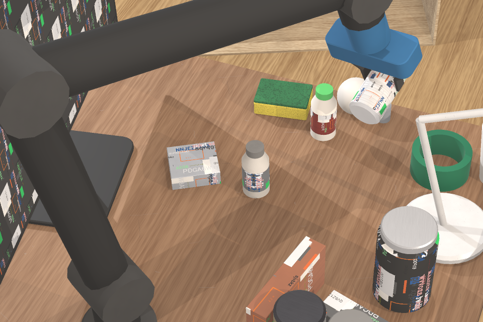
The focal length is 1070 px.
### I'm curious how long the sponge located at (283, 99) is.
About 0.1 m

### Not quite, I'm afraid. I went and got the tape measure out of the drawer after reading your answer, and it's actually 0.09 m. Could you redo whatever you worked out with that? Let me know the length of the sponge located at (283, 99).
0.09 m

